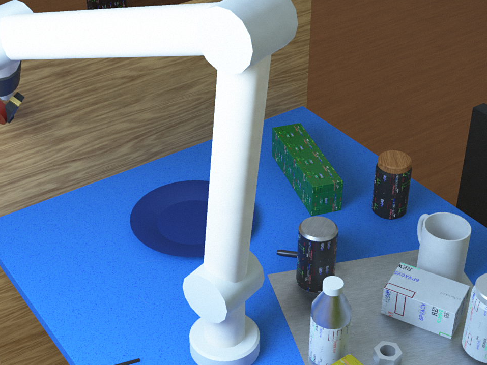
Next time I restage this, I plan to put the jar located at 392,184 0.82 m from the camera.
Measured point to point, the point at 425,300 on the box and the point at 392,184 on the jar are 0.28 m apart.
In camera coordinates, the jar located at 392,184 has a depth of 1.61 m.
